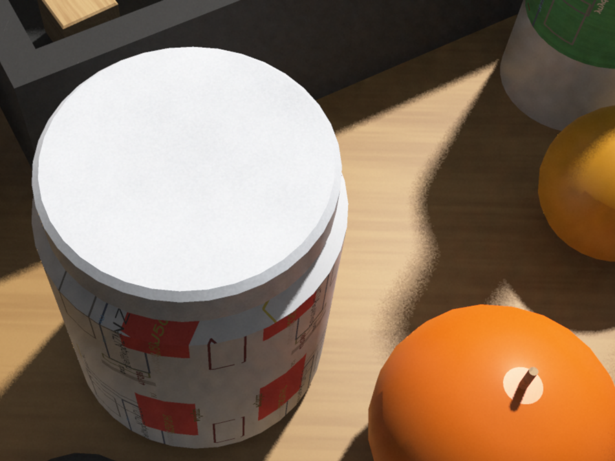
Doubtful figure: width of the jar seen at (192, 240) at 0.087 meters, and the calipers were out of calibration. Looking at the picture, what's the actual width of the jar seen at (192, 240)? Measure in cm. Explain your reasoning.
Depth ≈ 25.1 cm
Opposite edges: (36, 247), (342, 247)
Apparent size = 342 − 36 = 306 px
Focal length ≈ 920 px
Real size = depth × apparent size ÷ focal length = 25.1 × 306 ÷ 920 = 8.3 cm
